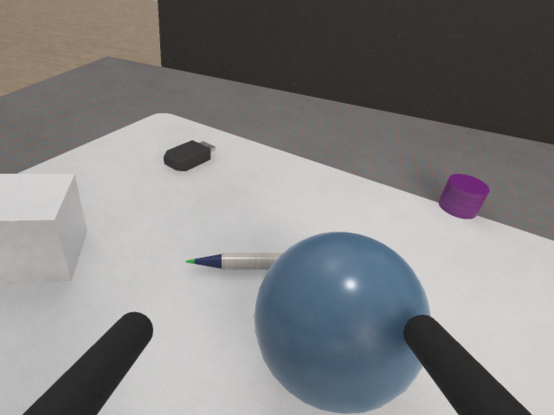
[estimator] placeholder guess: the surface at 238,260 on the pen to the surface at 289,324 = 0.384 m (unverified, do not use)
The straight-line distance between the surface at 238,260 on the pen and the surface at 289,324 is 0.084 m.
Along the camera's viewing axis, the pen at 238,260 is 0.202 m out.
